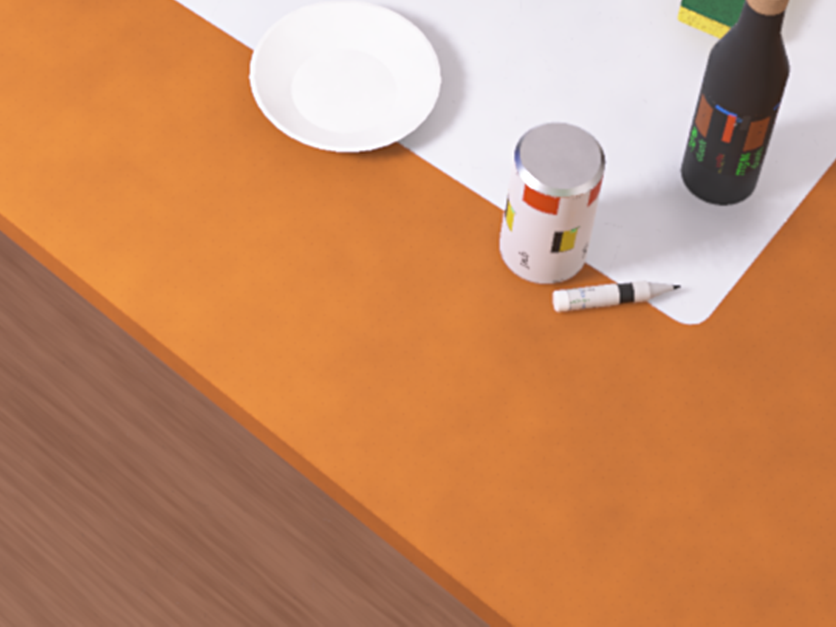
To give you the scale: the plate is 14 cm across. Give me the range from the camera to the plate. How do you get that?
Actual size = 14.0 cm (given)
Opposite edges: (251, 75), (438, 75)
Apparent size = 438 - 251 = 187 px
Focal length ~ 2460 px
Depth = focal length * actual size / apparent size = 2460 * 14.0 / 187 = 184.2 cm
